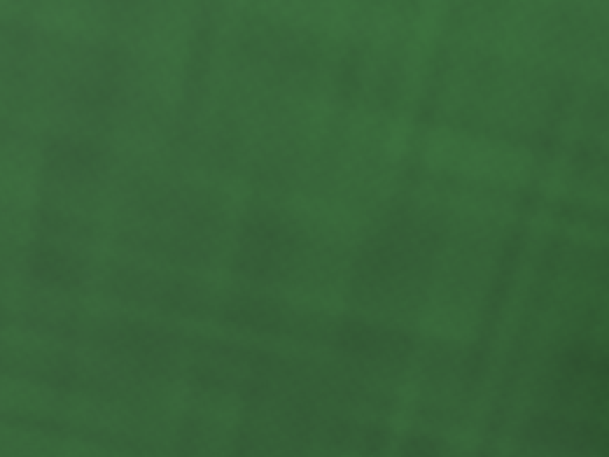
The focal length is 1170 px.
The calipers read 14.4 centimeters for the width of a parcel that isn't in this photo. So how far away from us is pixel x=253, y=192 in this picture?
Pixel x=253, y=192 is at a depth of 17.5 centimeters.
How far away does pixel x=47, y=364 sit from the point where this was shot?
The depth at pixel x=47, y=364 is 18.9 centimeters.
